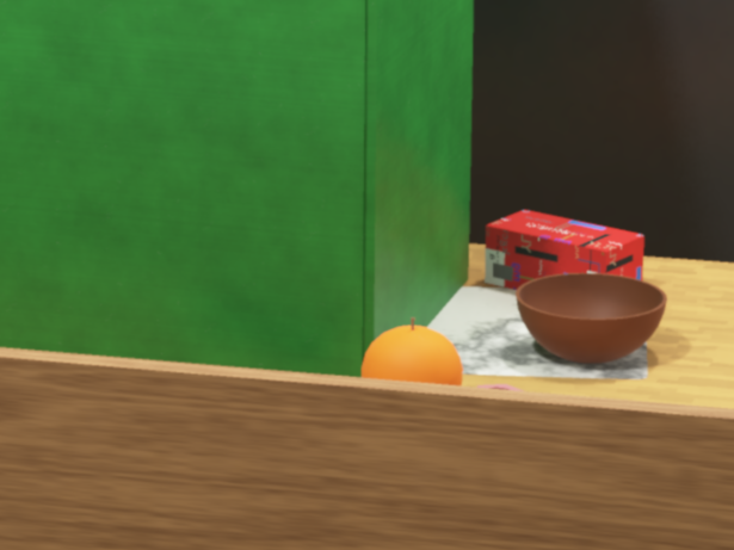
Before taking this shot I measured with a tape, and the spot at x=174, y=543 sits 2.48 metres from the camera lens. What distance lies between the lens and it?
2.48 metres

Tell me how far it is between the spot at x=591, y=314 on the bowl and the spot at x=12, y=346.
approx. 0.49 metres

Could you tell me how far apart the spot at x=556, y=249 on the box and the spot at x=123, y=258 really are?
approx. 0.41 metres

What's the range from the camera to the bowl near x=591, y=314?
approx. 2.95 metres

